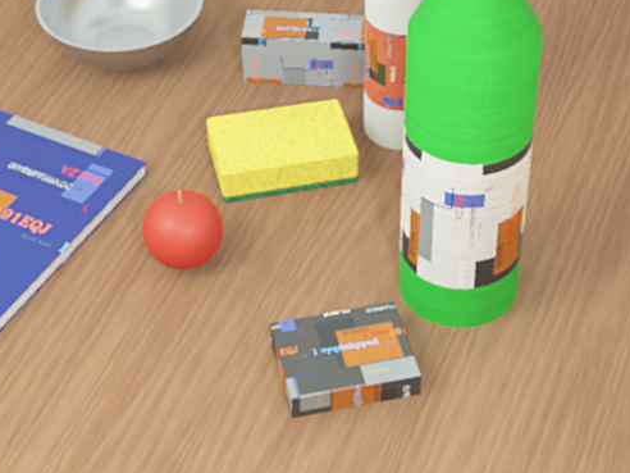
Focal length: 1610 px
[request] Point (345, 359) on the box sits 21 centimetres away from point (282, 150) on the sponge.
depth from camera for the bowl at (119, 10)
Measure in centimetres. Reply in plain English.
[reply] Depth: 139.9 centimetres.
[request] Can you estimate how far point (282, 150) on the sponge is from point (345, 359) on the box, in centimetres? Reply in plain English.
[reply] The stated value is 21 centimetres.
